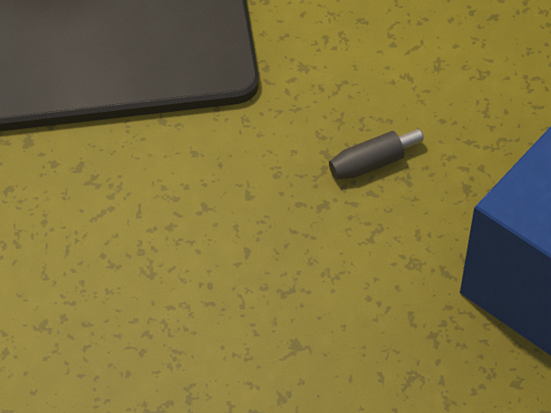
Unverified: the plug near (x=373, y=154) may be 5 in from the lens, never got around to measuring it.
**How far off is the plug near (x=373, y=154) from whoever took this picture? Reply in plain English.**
Close to 23.5 in.

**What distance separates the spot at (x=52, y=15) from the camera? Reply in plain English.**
25.3 in from the camera.

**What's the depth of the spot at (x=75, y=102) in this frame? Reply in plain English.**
Roughly 24.3 in.

